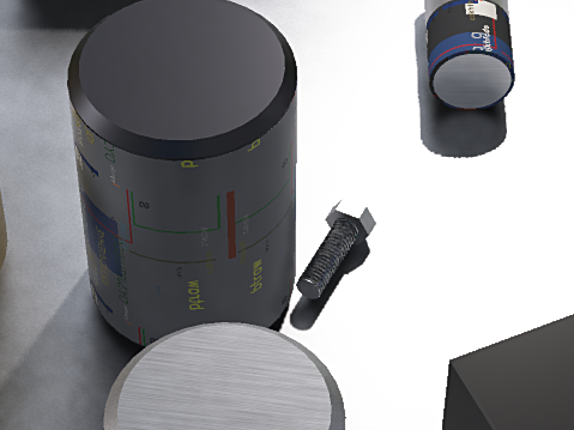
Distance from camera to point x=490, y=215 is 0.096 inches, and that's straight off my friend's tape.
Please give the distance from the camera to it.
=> It looks closer to 30 inches, so I'd double-check that 0.096 inches.
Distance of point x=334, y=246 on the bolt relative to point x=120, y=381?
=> About 7 inches
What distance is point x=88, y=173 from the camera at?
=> About 26 inches
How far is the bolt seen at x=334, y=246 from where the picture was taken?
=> About 29 inches
